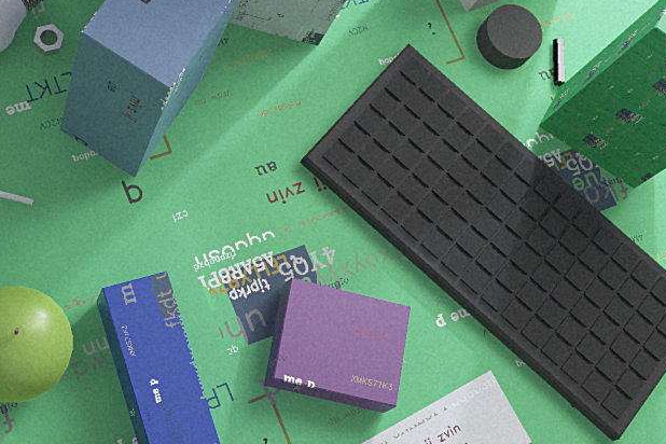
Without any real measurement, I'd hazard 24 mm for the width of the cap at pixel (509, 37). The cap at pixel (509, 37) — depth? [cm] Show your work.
Real size ≈ 5.1 cm
Opposite edges: (486, 59), (532, 13)
Size in pixels = √((532 − 486)² + (59 − 13)²) = 65 px
Focal length ≈ 1290 px
Depth = focal length × real size ÷ size in pixels = 1290 × 5.1 ÷ 65 = 101.2 cm
